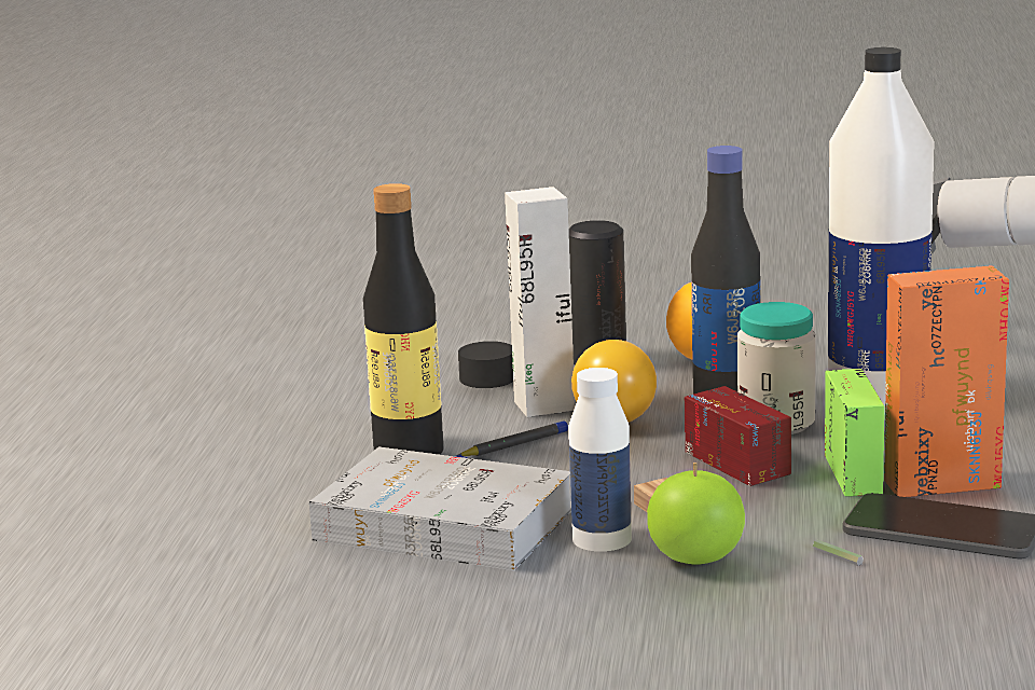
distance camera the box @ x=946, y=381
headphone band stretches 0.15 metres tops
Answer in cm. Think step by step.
Real span ≈ 17.9 cm
Edge pixels: (944, 492), (948, 269)
Span in pixels = √((948 - 944)² + (492 - 269)²) = 223 px
Focal length ≈ 2050 px
Distance from the camera = focal length · real span / span in pixels = 2050 · 17.9 / 223 = 164.6 cm
